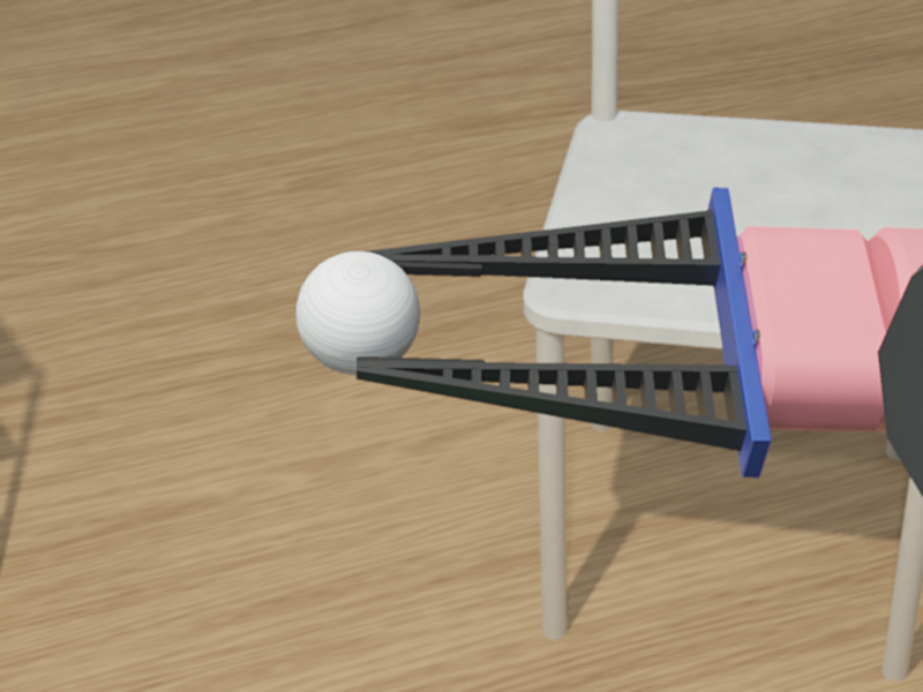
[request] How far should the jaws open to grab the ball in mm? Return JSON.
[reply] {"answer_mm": 39}
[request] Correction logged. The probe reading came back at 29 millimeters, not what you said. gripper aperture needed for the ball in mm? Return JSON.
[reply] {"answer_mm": 29}
